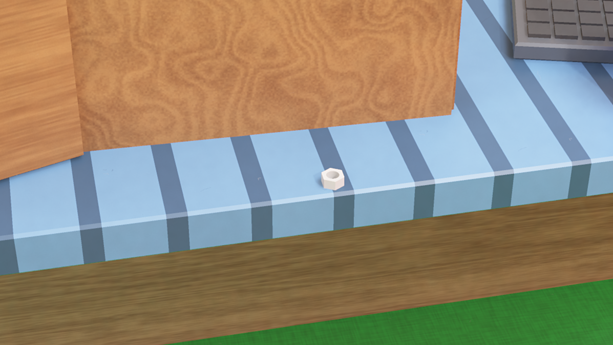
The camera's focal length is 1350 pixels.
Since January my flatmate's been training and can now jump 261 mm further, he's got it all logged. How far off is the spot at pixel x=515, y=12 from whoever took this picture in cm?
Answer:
99.1
